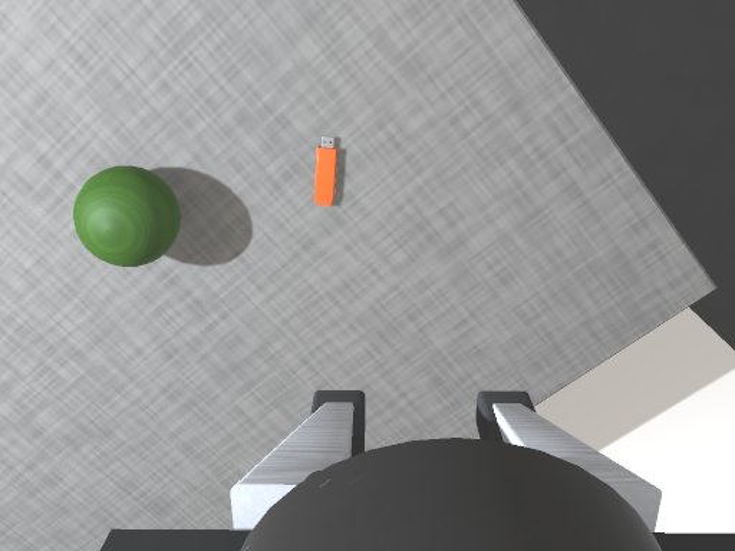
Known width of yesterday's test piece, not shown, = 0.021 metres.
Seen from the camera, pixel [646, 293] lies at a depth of 0.446 metres.
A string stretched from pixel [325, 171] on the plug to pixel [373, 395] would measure 0.175 metres.
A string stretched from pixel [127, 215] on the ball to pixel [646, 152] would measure 0.952 metres.
